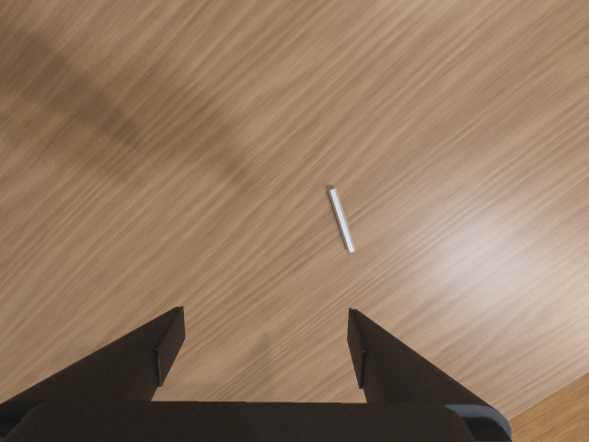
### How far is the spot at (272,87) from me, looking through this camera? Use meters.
0.255 m

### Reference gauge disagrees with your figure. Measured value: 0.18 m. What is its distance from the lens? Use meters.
0.18 m

